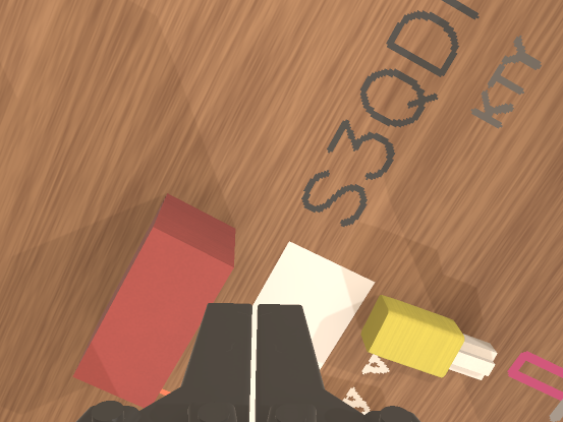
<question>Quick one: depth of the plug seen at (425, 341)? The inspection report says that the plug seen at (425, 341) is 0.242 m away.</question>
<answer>0.242 m</answer>
